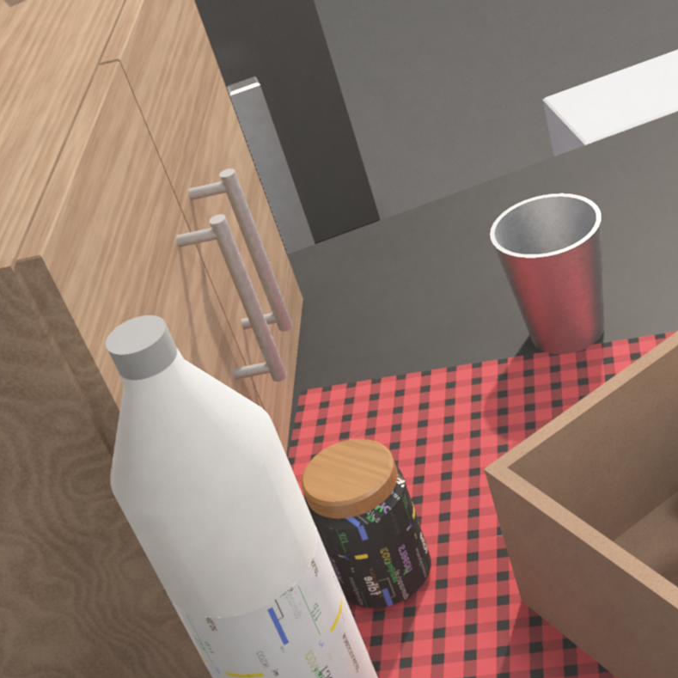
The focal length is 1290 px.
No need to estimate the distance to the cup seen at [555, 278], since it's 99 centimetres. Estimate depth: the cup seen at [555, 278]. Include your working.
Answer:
Depth = 99.0 cm (from the question)
So the depth is 99.0 cm.
